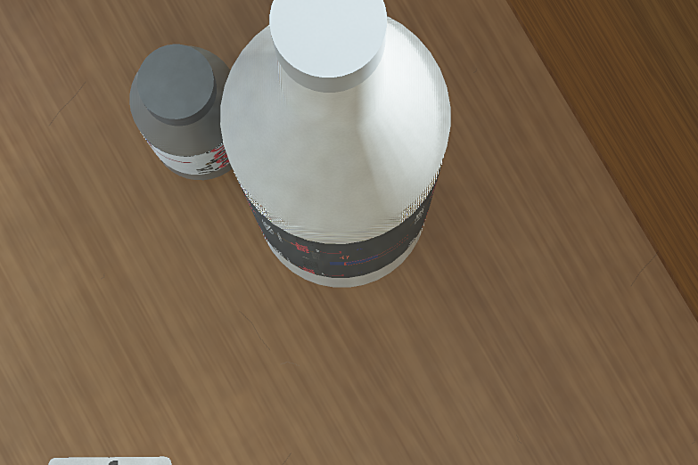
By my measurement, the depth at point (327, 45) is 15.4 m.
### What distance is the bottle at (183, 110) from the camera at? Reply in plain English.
23.5 in or so.

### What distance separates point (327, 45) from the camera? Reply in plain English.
Roughly 15.4 in. The 15.4 m figure must have the wrong number or unit.

